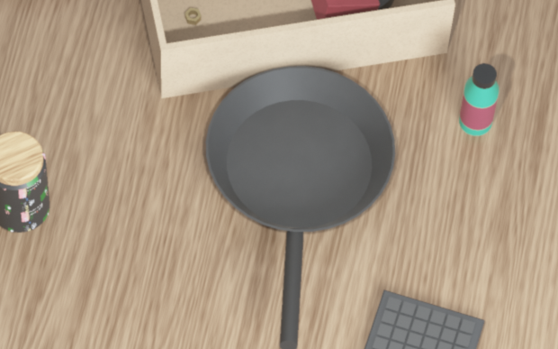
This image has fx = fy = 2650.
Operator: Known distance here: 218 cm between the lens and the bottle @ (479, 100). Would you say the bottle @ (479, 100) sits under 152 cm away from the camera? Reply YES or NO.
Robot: NO
